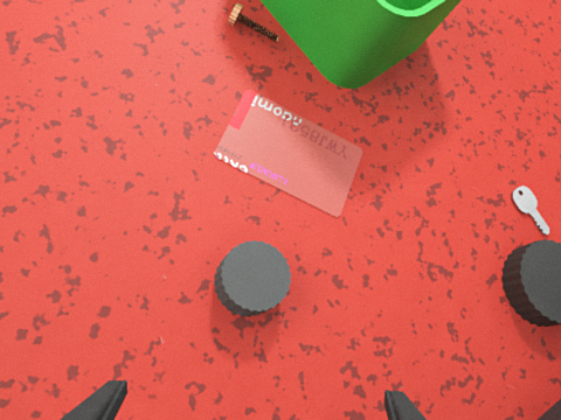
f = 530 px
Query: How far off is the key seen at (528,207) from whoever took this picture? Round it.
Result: 0.37 meters.
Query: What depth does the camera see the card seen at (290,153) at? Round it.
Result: 0.33 meters.
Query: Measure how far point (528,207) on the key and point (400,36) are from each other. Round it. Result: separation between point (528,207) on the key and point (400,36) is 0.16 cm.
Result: It looks closer to 0.16 meters, so I'd double-check that 0.16 cm.
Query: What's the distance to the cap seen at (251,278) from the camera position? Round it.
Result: 0.28 meters.
